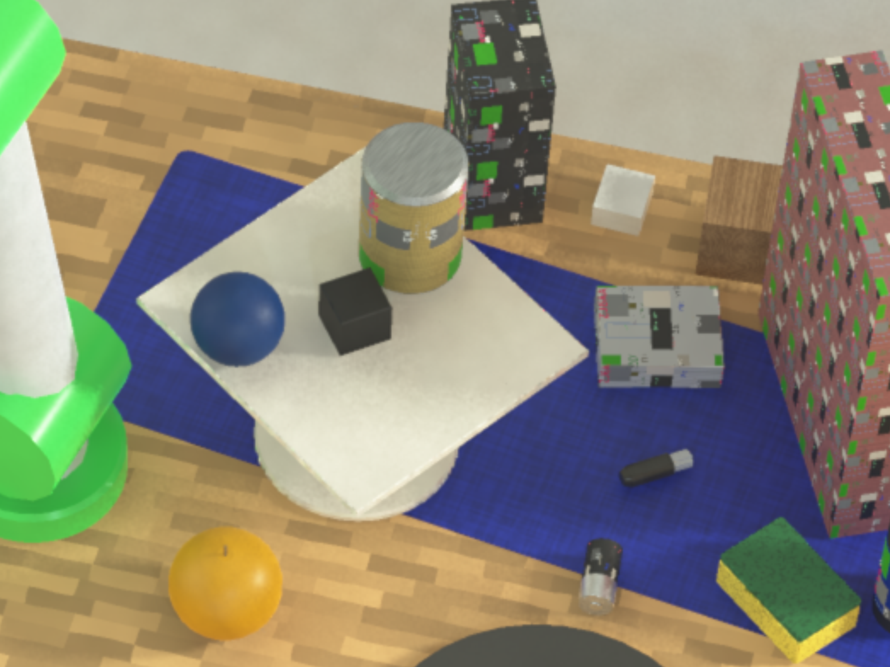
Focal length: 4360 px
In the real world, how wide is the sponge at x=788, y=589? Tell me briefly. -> I'd estimate 7 centimeters.
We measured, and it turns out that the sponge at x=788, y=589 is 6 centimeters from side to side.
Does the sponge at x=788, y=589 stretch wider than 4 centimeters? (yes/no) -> yes
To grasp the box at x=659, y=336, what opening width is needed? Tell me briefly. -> 8 centimeters wide.
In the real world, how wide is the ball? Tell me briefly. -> 6 centimeters
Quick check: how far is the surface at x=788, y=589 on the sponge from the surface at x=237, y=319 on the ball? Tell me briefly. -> Straight line: 40 centimeters.
